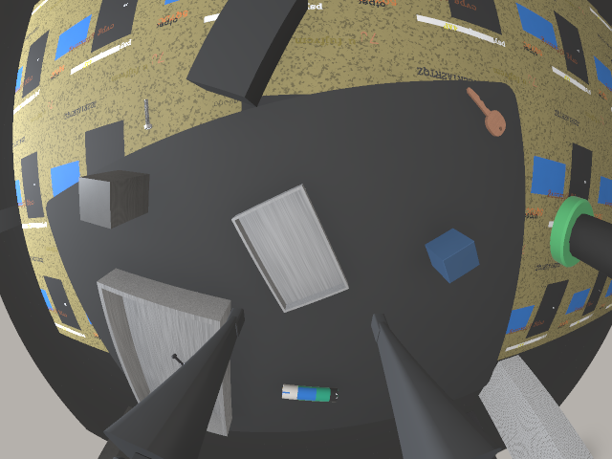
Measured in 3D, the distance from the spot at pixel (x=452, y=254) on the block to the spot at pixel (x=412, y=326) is 4.1 inches.
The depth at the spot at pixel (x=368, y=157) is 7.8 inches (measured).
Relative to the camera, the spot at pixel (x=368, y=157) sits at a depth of 7.8 inches.
